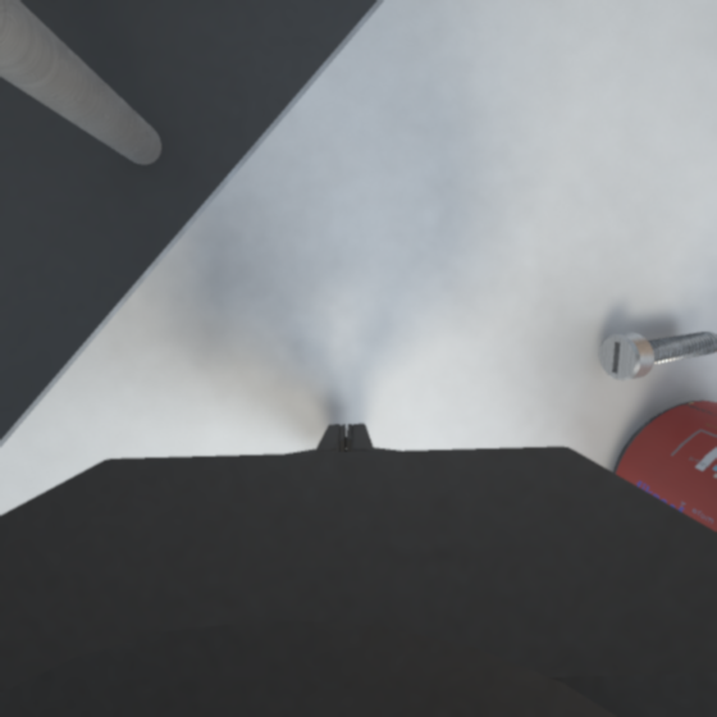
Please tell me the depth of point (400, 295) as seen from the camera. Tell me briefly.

12.9cm from the camera.

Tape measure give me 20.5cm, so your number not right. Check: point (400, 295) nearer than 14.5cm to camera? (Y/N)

N

